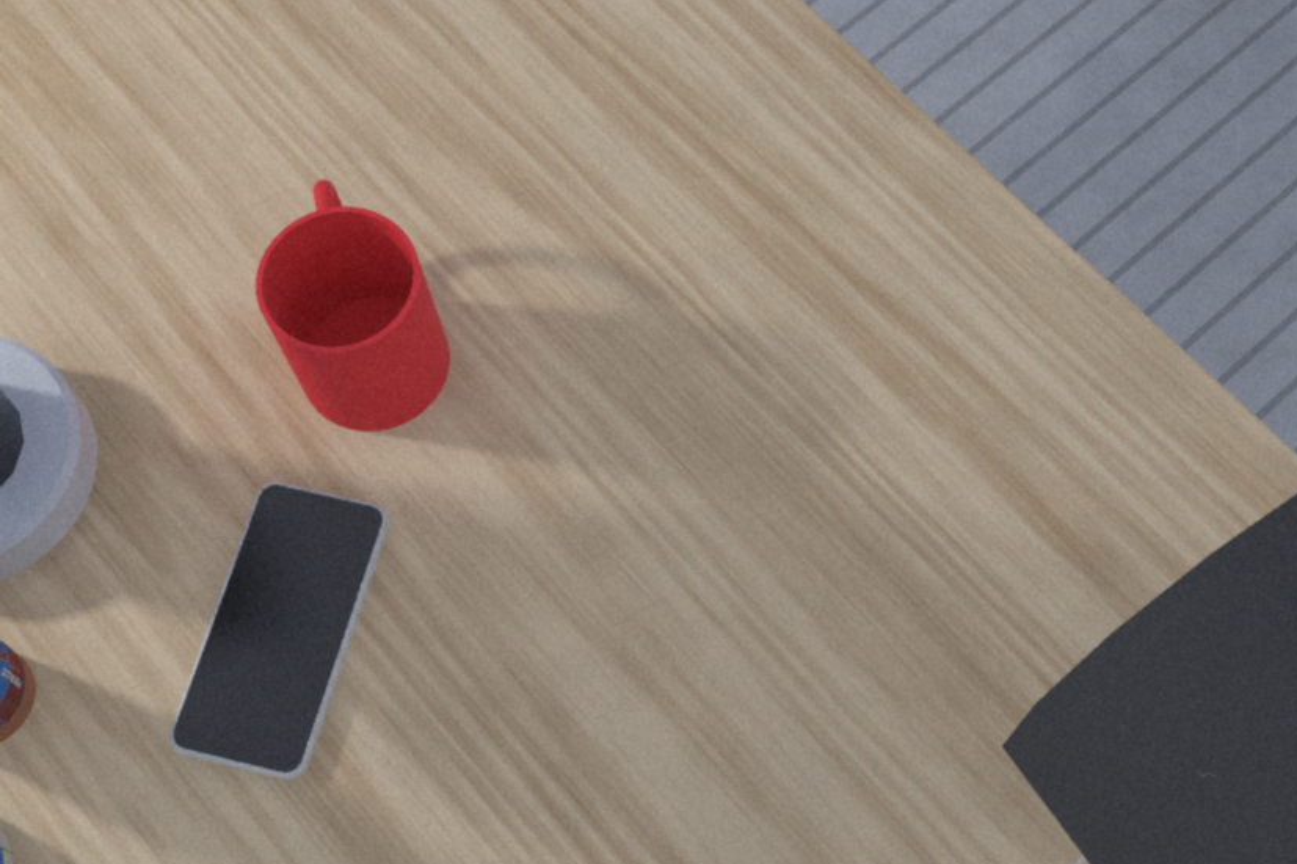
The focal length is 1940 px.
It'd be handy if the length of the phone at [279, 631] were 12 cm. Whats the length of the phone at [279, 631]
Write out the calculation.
Distance ≈ 95.2 cm
Edges: (233, 766), (325, 493)
Apparent size = √((325 - 233)² + (766 - 493)²) = 288 px
Real size = distance · apparent size / focal length = 95.2 · 288 / 1940 = 14.1 cm
